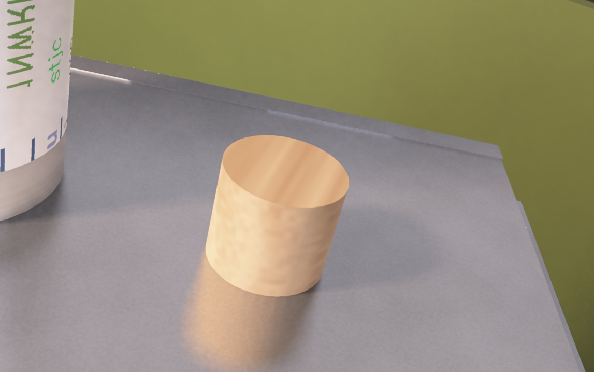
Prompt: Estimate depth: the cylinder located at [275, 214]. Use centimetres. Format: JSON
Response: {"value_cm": 17.8}

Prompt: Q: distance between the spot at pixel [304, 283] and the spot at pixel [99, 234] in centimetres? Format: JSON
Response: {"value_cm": 5.5}

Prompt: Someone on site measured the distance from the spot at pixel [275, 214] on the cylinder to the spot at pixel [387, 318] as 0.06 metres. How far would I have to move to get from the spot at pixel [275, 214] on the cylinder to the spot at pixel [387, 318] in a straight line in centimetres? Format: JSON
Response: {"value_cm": 6}

